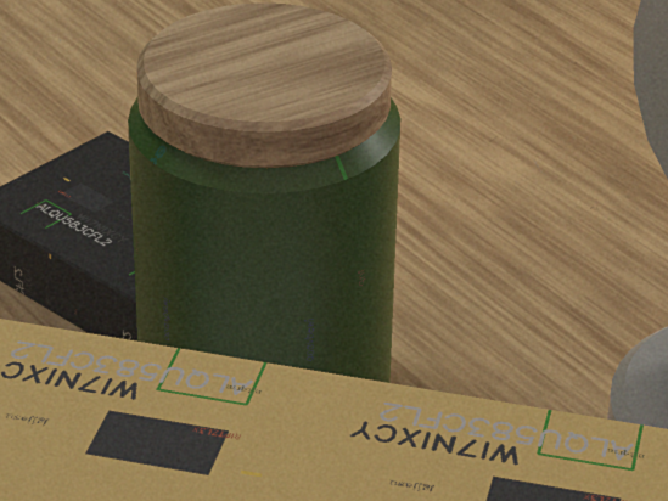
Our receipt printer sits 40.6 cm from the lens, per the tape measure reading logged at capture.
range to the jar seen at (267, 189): 59.2 cm.
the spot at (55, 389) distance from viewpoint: 33.2 cm.
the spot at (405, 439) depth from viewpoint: 32.3 cm.
